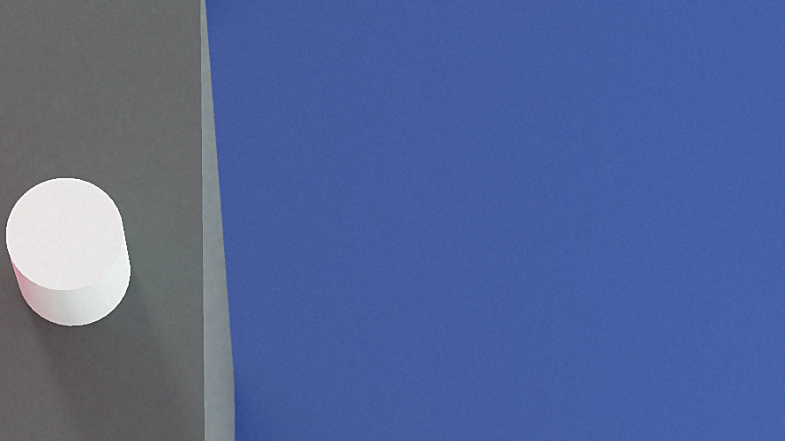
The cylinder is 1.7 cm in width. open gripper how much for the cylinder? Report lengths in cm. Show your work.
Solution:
Actual span ≈ 1.7 cm (as stated)
No estimate is needed, so the answer is 1.7 cm.
